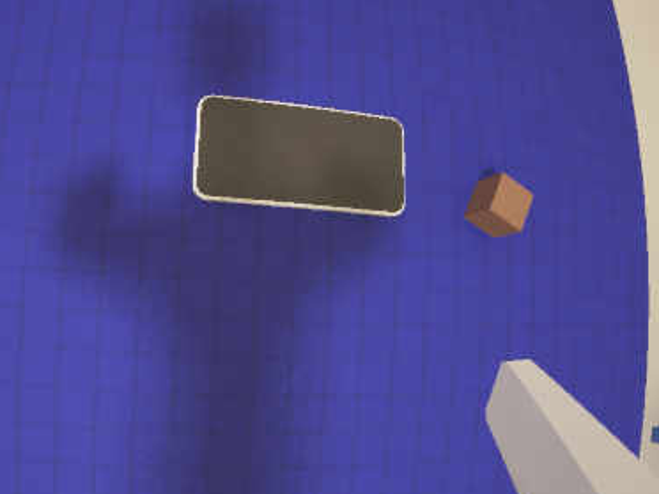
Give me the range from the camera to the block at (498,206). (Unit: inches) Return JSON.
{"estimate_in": 16.9}

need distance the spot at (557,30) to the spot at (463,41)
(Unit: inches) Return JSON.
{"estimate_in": 5}

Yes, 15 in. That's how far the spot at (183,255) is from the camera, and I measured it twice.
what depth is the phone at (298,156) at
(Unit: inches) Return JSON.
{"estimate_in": 16}

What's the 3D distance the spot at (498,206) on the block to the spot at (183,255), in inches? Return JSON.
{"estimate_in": 9.2}

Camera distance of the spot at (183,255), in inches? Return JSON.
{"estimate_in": 15}

